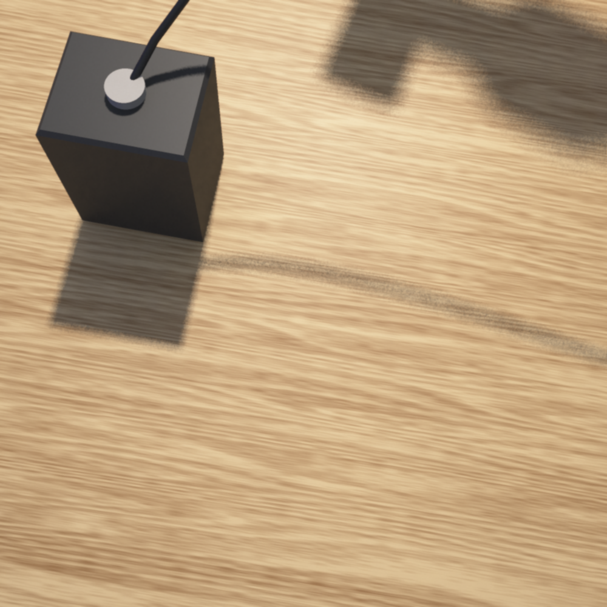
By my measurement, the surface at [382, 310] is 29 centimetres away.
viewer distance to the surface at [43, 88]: 31.3 centimetres
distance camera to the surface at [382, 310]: 29 centimetres
